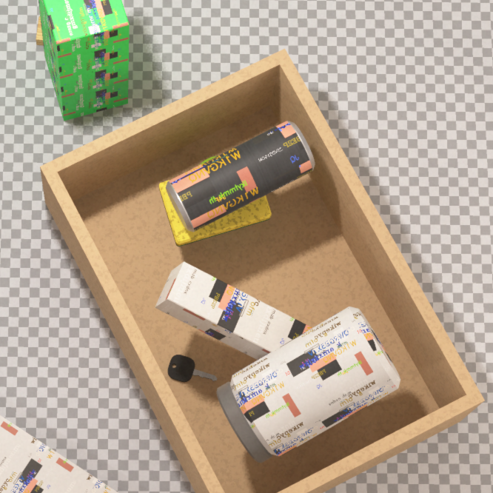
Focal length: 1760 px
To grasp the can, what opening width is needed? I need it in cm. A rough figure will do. around 5 centimeters
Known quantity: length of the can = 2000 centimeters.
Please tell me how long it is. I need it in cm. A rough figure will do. Roughly 14 centimeters. The 2000 centimeters figure must have the wrong number or unit.
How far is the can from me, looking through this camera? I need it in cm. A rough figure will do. around 162 centimeters
